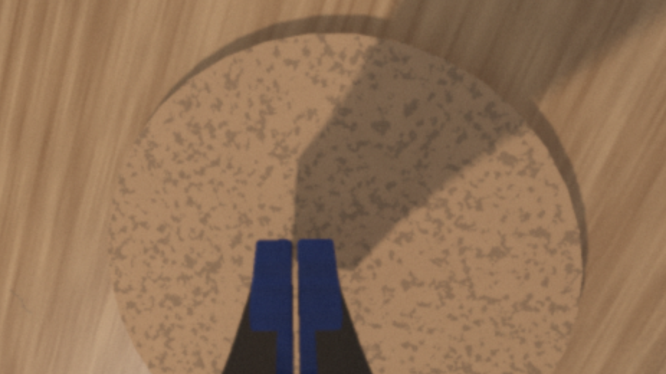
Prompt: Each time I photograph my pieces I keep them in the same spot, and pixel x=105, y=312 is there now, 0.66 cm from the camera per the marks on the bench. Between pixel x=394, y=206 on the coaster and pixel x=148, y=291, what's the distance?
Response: 6.1 cm

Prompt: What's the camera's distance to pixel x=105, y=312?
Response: It looks closer to 14.8 cm, so I'd double-check that 0.66 cm.

